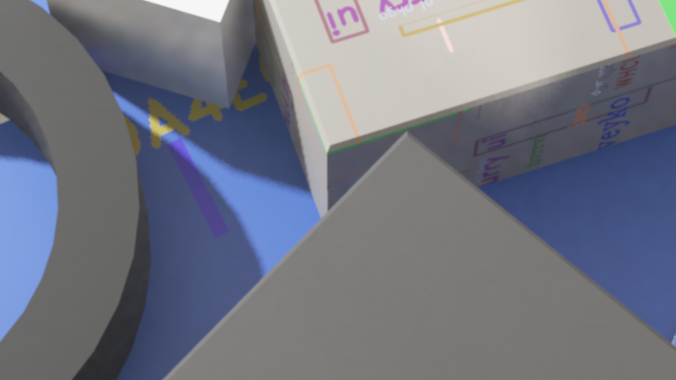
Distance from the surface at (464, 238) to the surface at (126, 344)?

99 mm

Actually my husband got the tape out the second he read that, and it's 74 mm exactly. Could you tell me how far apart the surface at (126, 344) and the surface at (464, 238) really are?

74 mm

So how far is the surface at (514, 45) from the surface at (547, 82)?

6 mm

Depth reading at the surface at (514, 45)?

250 mm

